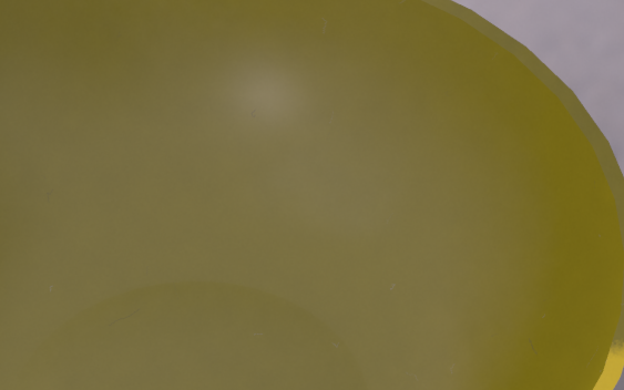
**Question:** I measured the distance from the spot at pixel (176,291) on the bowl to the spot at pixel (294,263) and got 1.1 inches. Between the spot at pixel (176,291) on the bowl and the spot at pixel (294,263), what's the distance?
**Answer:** I'll go with the given 1.1 inches.

